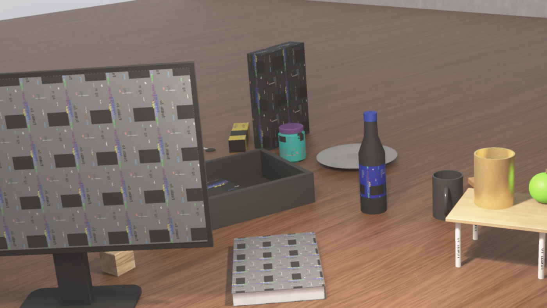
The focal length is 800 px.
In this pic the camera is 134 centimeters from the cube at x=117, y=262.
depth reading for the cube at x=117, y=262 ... 134 centimeters
